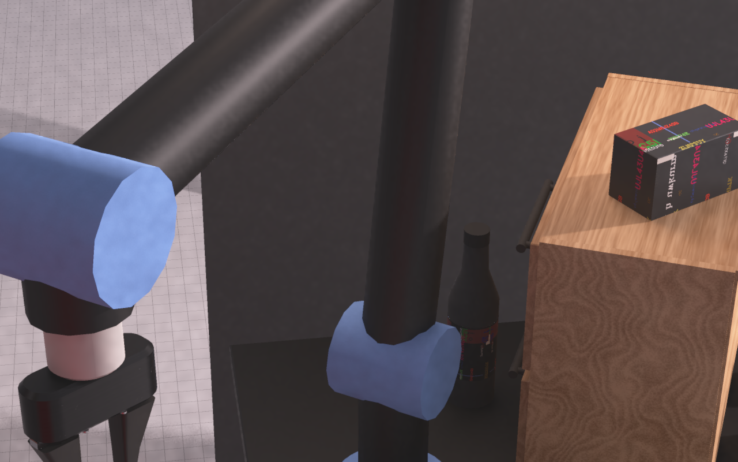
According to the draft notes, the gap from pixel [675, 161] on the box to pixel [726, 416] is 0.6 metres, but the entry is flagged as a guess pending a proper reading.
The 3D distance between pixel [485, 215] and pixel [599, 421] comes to 0.8 metres.
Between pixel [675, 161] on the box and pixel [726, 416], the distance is 0.4 metres.
